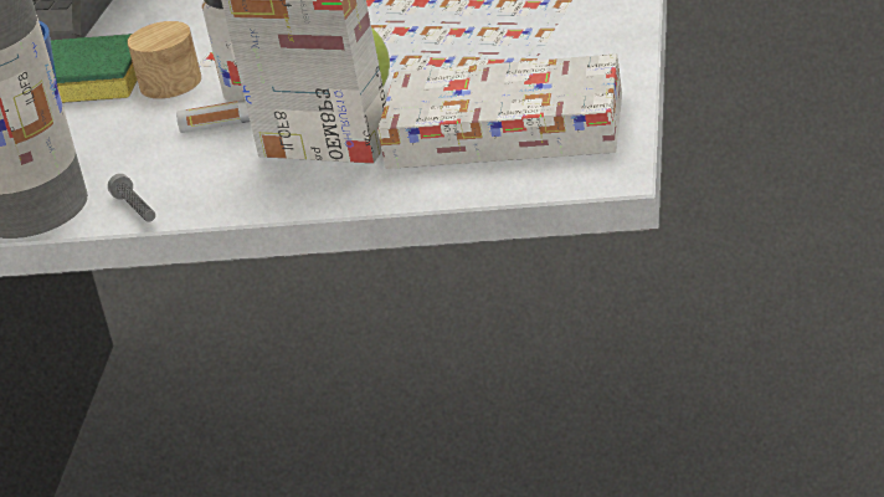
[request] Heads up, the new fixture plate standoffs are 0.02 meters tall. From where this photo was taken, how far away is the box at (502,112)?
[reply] 1.57 meters.
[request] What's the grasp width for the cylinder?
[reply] 0.05 meters.
